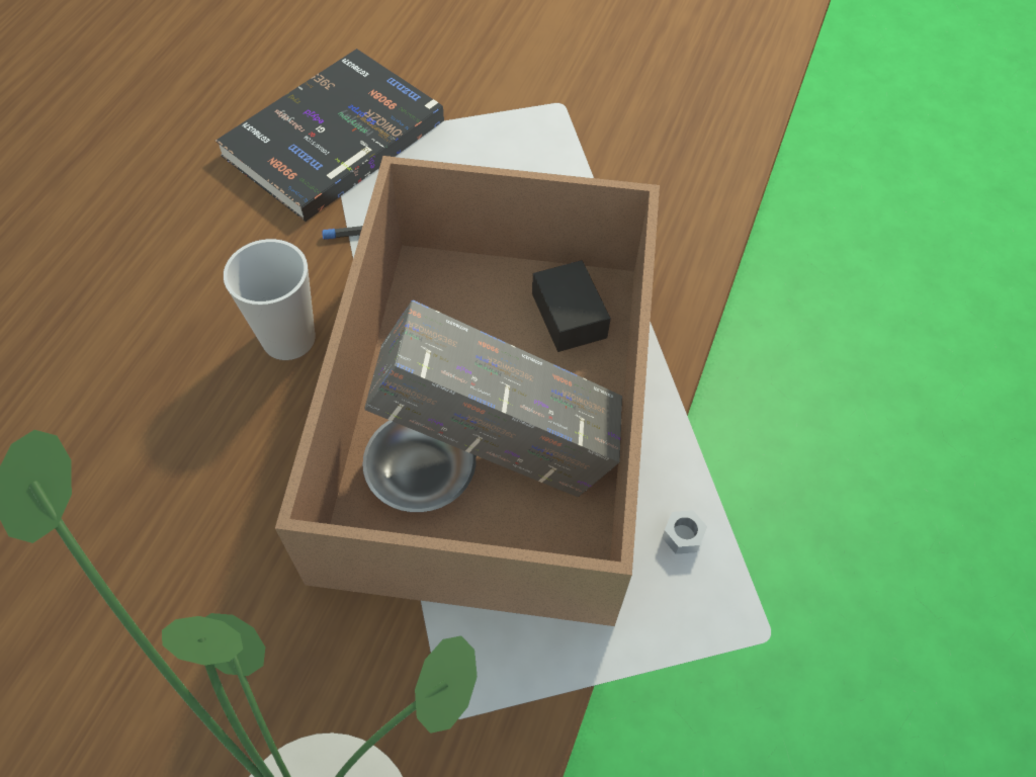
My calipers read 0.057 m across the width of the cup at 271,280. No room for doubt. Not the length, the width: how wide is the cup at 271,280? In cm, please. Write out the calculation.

Real span = 5.7 cm, as given
So the width is 5.7 cm.
